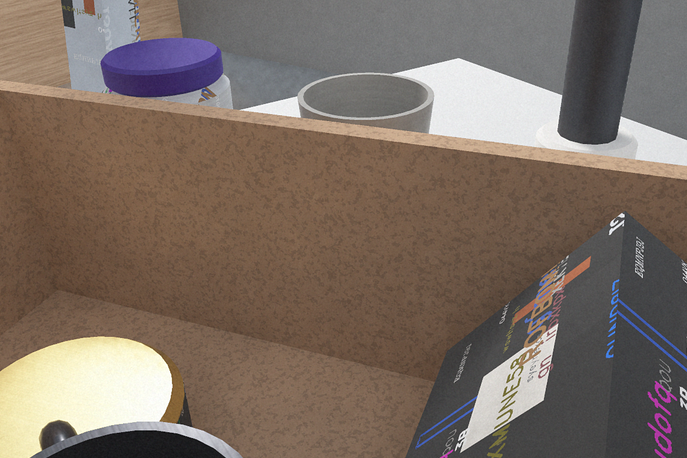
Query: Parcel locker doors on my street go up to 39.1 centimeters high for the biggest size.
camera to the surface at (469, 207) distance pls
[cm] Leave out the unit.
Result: 26.2
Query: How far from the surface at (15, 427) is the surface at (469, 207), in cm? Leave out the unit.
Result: 18.7
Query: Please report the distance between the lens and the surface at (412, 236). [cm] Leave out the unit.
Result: 27.8
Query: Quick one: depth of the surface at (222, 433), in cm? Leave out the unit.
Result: 29.1
